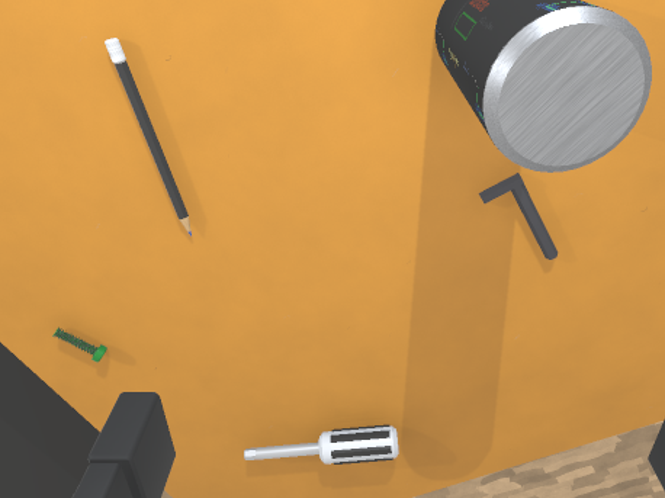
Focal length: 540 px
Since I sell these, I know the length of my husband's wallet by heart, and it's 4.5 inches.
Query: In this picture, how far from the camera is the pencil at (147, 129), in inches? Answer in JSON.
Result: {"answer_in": 12.3}
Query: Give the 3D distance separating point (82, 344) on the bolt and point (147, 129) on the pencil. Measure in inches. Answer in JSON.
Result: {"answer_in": 6.9}
